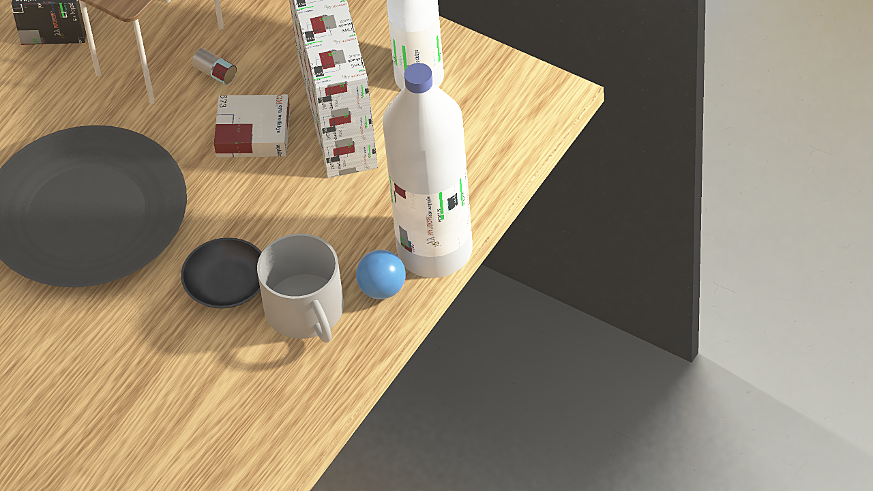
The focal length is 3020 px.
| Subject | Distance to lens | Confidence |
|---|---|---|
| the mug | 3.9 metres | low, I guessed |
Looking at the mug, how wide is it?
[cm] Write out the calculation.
Depth ~ 340.0 cm
Opposite edges: (261, 295), (340, 284)
Span in pixels = sqrt((340 - 261)**2 + (295 - 284)**2) = 80 px
True span = depth * span in pixels / focal length = 340.0 * 80 / 3020 = 9.0 cm
